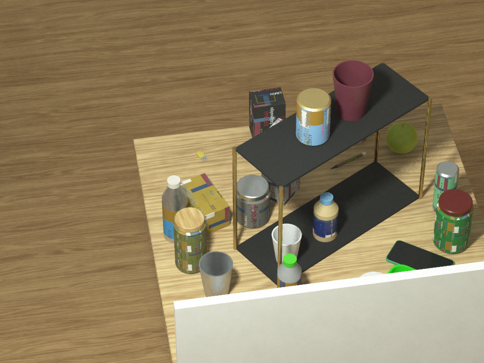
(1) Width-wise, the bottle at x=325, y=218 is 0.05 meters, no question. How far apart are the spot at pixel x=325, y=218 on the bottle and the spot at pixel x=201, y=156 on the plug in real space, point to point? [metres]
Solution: Roughly 0.37 meters
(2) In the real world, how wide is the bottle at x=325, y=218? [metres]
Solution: 0.05 meters
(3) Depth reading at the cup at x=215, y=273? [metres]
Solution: Roughly 3.54 meters
